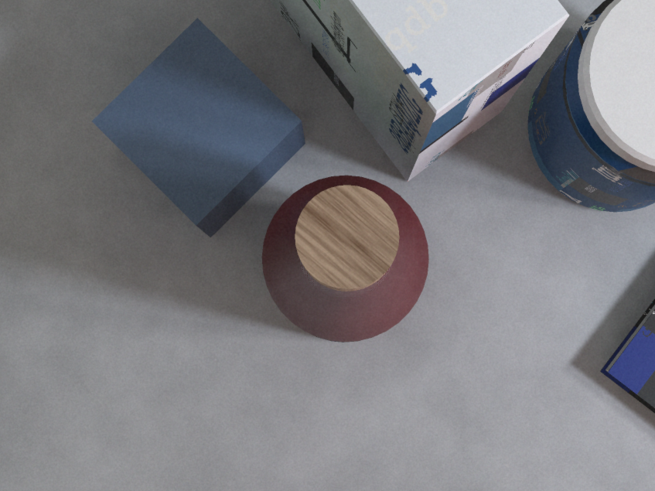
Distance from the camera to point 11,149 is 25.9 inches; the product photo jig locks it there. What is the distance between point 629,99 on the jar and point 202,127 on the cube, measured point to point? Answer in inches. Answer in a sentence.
It comes to 7.5 inches.

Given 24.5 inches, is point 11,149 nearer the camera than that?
nope

